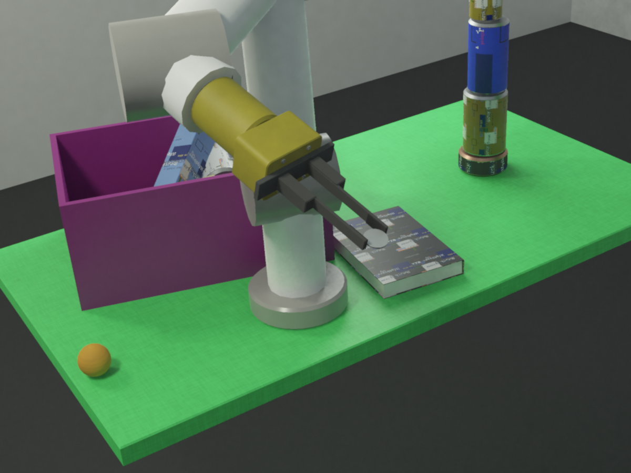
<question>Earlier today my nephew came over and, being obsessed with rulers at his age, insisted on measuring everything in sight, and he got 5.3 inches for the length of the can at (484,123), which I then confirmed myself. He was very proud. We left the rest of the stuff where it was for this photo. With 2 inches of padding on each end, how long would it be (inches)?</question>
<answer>9.3 inches</answer>
